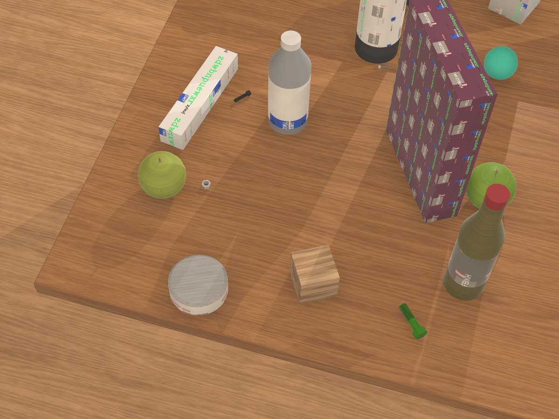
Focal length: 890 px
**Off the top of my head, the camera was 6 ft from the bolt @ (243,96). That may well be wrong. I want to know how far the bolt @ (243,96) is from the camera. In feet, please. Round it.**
5 ft

